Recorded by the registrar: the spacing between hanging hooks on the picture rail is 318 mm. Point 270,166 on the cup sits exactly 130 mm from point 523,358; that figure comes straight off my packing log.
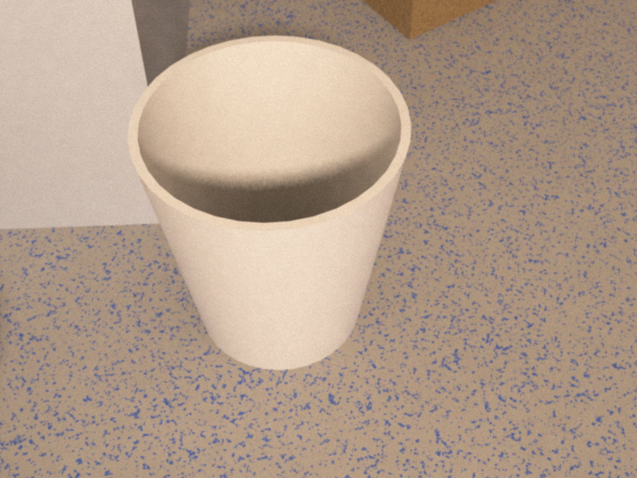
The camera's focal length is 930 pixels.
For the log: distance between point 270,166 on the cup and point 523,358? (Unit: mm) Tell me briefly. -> 130 mm, as you mentioned.
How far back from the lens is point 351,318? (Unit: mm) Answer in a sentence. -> The depth is 369 mm.
